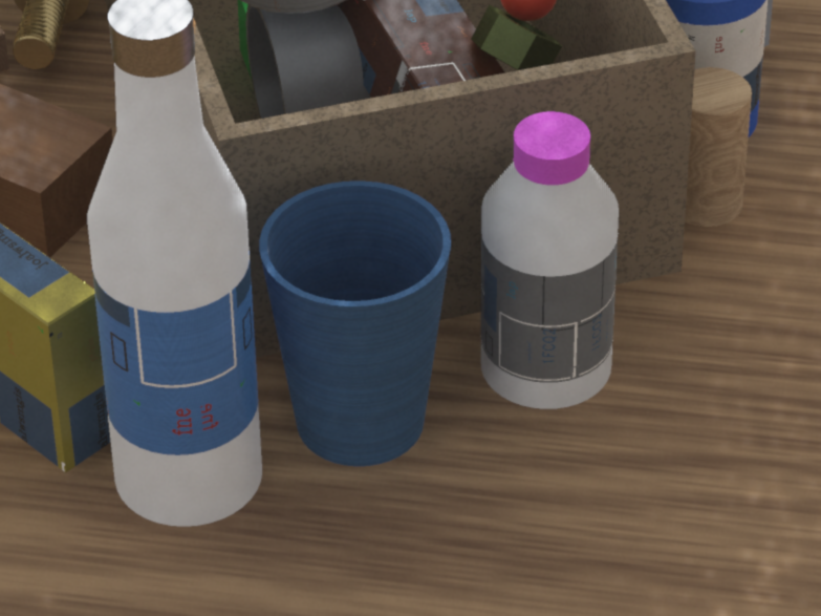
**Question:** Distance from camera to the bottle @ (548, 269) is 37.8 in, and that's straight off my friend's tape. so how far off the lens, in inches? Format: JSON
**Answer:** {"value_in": 37.8}

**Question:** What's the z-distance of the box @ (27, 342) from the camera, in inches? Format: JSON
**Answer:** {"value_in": 37.7}

